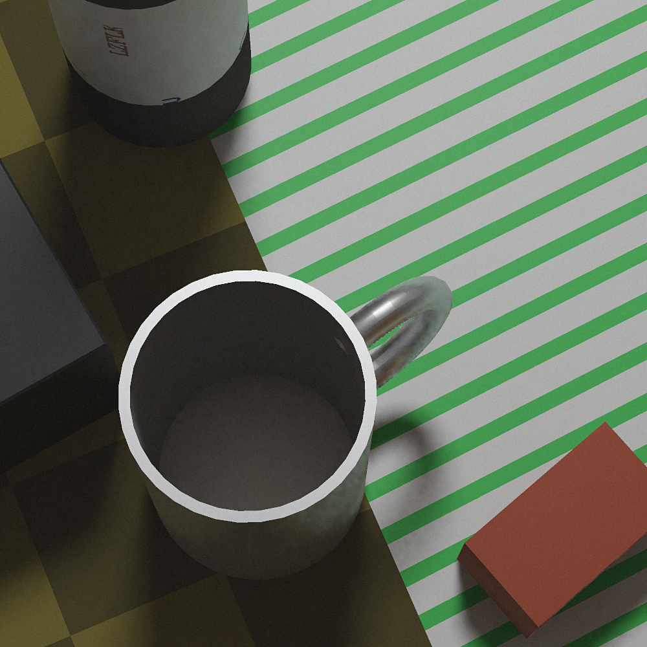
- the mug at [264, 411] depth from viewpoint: 25.9in
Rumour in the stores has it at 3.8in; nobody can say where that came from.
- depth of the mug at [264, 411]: 25.9in
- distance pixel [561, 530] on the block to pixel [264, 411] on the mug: 4.1in
